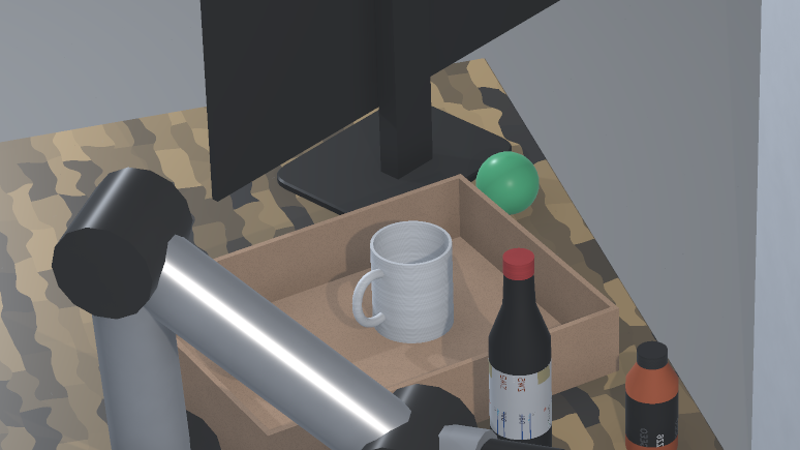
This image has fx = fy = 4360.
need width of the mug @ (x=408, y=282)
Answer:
Roughly 0.1 m.
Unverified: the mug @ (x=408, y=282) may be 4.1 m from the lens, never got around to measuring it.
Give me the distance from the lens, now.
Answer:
Roughly 4.4 m.
